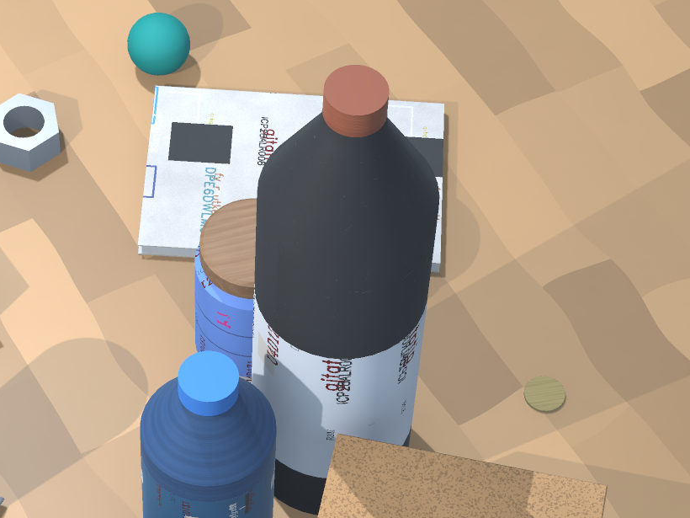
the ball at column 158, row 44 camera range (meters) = 1.54
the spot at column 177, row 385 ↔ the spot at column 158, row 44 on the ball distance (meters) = 0.32
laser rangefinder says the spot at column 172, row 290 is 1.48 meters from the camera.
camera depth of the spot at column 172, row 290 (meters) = 1.48
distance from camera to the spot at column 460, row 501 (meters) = 1.29
